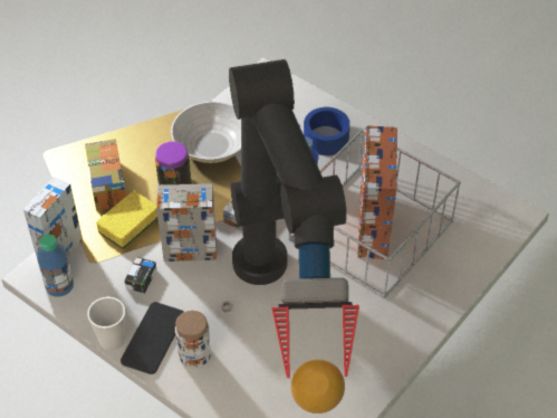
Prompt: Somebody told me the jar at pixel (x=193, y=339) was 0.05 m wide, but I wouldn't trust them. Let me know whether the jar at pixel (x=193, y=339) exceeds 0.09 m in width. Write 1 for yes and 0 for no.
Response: 0

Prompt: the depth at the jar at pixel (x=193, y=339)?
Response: 1.97 m

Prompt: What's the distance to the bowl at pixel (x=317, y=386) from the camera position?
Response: 1.7 m

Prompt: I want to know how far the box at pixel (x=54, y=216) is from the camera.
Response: 2.09 m

